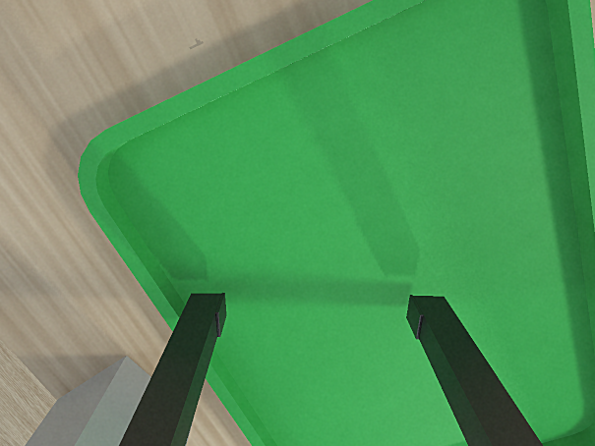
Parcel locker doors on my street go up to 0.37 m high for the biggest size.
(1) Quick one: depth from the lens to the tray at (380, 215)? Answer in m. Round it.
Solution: 0.15 m, roughly.
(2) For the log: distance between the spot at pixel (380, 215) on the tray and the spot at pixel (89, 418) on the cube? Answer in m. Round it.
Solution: roughly 0.14 m
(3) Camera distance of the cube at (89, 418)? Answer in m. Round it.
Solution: Approximately 0.14 m.
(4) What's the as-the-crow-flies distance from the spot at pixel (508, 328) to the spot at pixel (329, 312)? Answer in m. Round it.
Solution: The distance is about 0.08 m.
